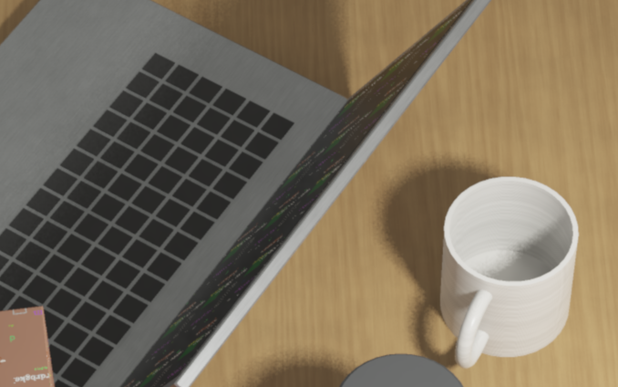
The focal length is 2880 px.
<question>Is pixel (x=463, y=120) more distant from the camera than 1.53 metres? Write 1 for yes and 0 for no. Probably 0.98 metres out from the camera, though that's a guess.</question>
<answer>1</answer>
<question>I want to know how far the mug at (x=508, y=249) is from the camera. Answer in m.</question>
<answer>It's roughly 1.85 metres from the lens.</answer>
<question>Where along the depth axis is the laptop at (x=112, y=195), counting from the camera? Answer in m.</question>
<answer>The depth is 1.87 metres.</answer>
